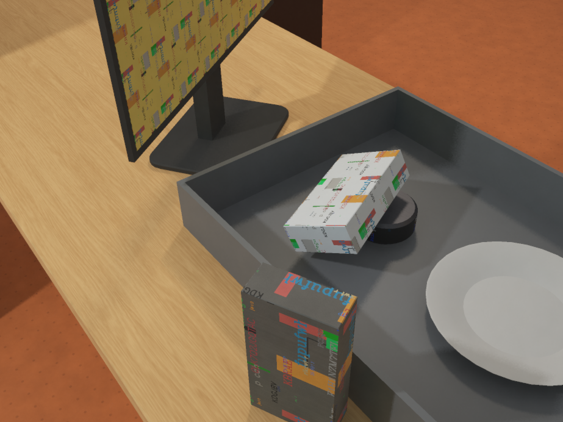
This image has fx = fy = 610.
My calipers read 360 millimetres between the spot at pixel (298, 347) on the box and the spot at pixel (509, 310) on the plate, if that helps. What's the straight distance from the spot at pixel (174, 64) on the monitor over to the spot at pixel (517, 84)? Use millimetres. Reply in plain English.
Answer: Straight line: 2258 millimetres.
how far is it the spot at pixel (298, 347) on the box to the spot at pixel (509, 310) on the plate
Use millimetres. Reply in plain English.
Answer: It comes to 360 millimetres.
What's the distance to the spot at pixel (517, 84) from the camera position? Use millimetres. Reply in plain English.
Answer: Depth: 2760 millimetres.
